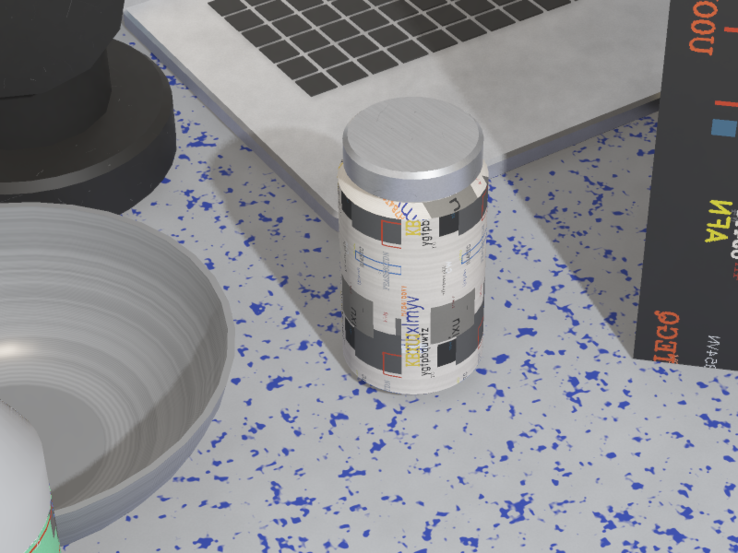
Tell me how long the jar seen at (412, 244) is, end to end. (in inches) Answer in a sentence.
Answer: The span of the jar seen at (412, 244) along its longest direction is 5 in.
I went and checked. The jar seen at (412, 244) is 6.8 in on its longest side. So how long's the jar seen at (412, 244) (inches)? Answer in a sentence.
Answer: The span of the jar seen at (412, 244) along its longest direction is 6.8 in.
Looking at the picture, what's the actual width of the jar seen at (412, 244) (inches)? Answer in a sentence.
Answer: The true width of the jar seen at (412, 244) is 3.2 in.
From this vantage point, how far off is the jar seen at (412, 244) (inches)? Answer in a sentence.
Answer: The distance from the camera to the jar seen at (412, 244) is 39.2 in.
